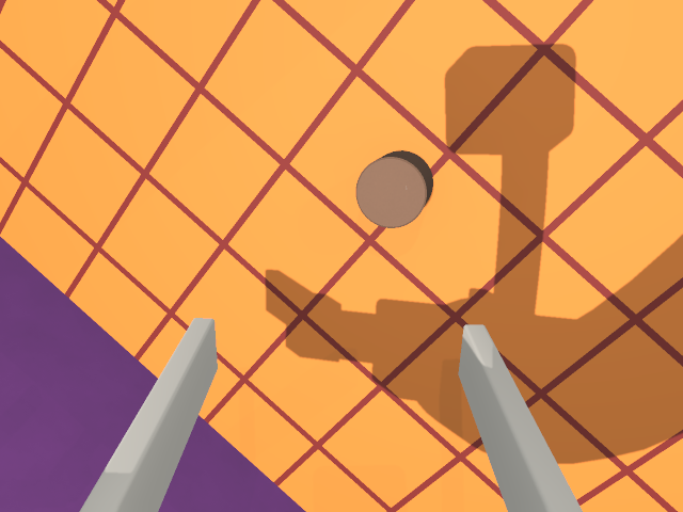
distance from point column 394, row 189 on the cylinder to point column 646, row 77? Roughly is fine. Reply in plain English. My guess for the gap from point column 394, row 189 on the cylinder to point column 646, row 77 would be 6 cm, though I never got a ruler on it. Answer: It's about 9 cm.
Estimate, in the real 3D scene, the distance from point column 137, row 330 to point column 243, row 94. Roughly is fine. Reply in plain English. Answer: Around 13 cm, point to point.
